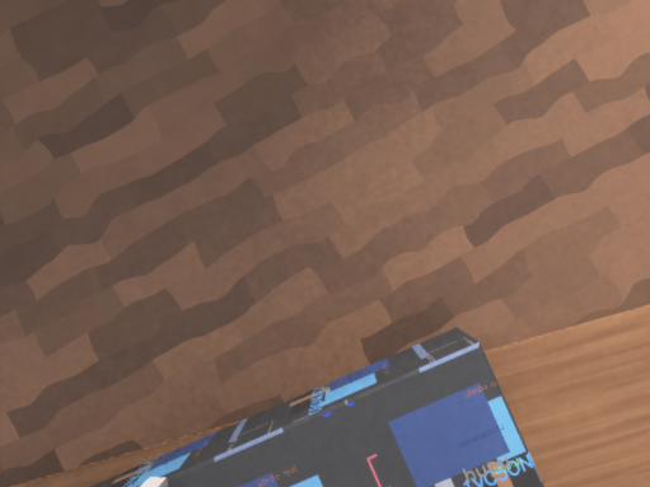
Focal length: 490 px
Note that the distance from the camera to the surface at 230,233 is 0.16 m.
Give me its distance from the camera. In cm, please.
16 cm.
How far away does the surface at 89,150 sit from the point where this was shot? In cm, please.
16.2 cm.
